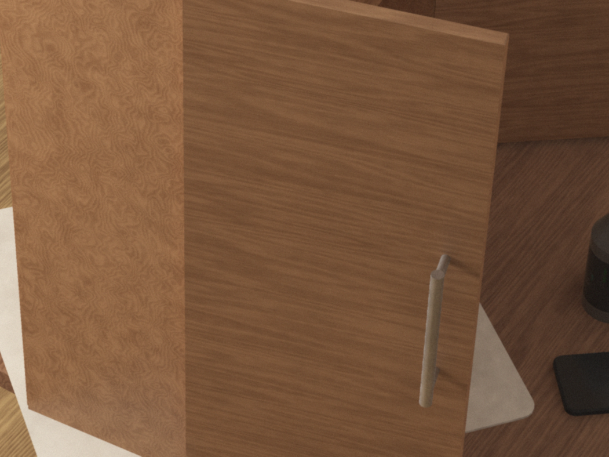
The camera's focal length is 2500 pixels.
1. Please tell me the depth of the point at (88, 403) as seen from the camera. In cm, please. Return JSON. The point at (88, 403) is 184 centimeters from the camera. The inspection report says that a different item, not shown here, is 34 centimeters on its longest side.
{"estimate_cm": 184}
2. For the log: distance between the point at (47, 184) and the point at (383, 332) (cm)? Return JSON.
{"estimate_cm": 25}
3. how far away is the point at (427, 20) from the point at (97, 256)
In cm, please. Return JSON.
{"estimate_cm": 36}
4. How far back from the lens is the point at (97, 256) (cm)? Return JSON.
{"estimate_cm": 172}
